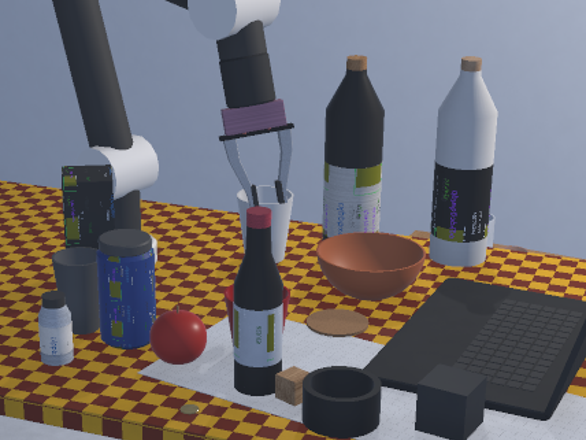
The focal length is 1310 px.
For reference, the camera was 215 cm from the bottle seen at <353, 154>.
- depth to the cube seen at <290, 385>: 176 cm
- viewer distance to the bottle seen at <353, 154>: 215 cm
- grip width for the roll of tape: 10 cm
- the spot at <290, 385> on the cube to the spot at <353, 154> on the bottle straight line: 54 cm
